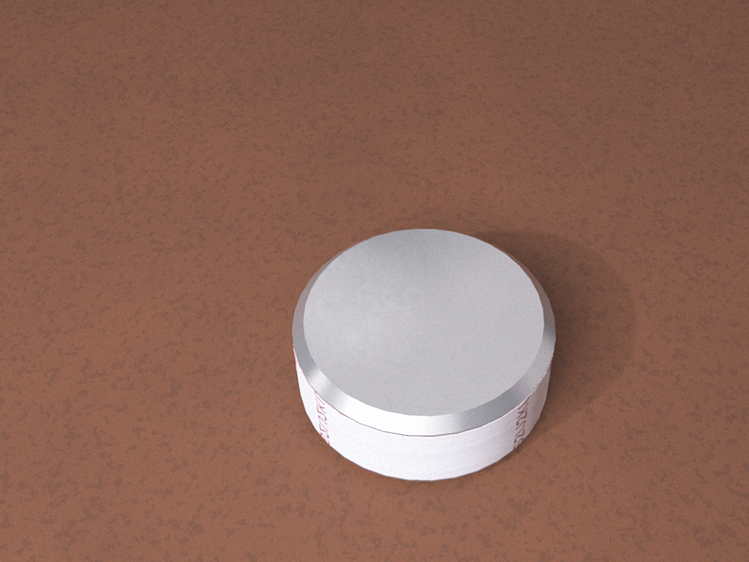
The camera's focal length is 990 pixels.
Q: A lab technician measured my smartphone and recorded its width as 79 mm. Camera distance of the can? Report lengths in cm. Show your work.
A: Real size ≈ 8.1 cm
Edge pixels: (294, 354), (552, 354)
Size in pixels = 552 - 294 = 258 px
Depth = focal length * real size / size in pixels = 990 * 8.1 / 258 = 31.1 cm
